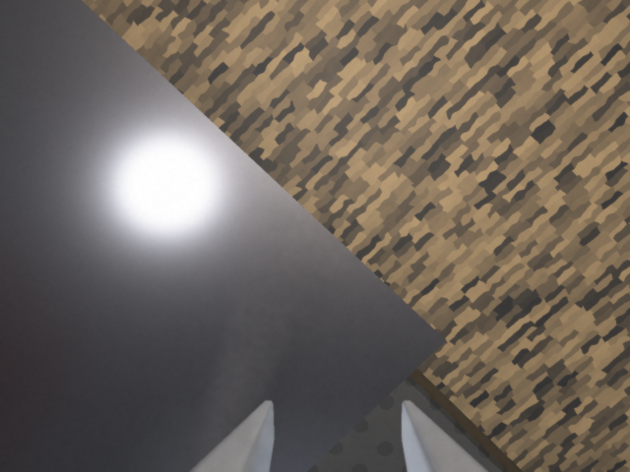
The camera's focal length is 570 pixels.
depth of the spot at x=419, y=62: 108.2 centimetres
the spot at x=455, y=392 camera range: 120.5 centimetres
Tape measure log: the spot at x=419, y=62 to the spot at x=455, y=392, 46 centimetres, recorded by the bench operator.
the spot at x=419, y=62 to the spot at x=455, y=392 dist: 46 centimetres
